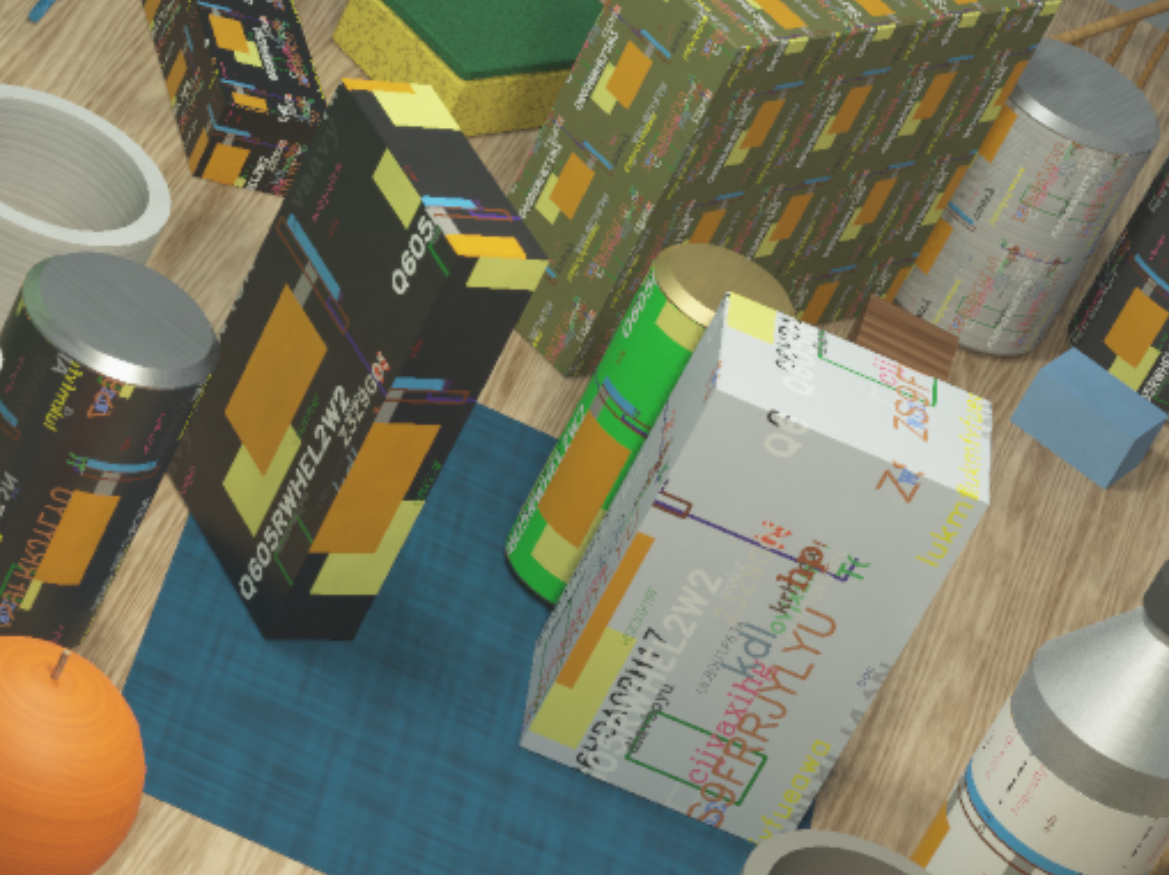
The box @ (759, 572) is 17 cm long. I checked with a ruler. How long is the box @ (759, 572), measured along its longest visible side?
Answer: 17 cm
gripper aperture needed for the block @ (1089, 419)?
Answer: 5 cm
